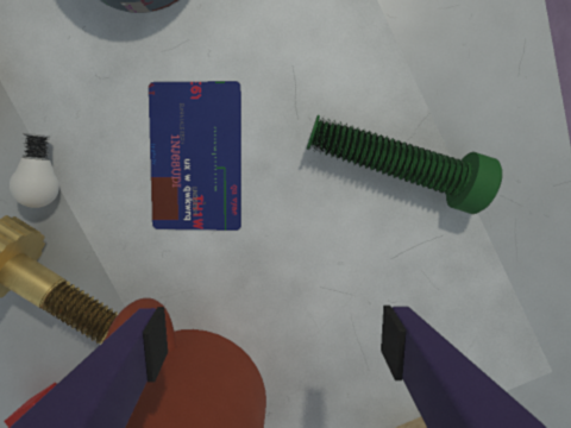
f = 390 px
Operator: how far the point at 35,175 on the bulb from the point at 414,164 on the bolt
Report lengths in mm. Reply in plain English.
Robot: About 203 millimeters.
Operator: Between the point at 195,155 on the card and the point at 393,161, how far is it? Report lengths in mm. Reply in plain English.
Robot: I get 110 millimeters.
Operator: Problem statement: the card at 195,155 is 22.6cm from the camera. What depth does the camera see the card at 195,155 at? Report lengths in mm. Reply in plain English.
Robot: Based on your figure, 226 millimeters.
